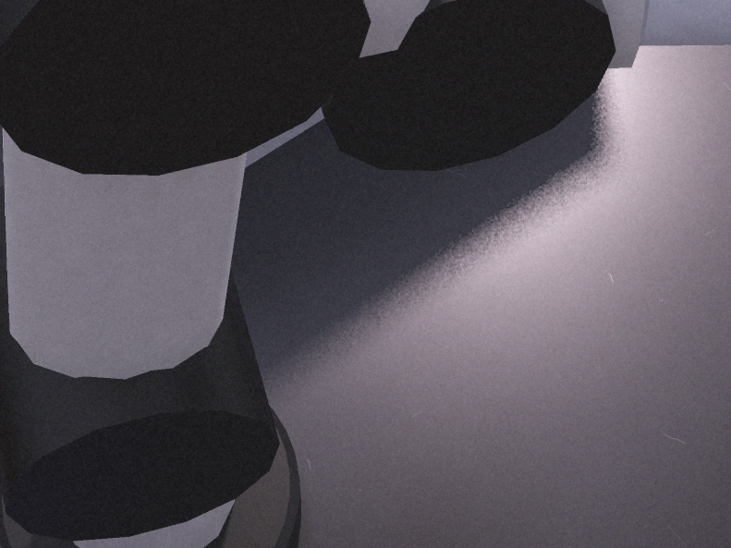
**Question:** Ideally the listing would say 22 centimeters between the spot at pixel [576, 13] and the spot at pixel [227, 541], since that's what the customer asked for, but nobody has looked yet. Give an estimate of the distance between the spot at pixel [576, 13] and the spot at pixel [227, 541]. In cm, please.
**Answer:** The distance is about 31.6 centimetres.

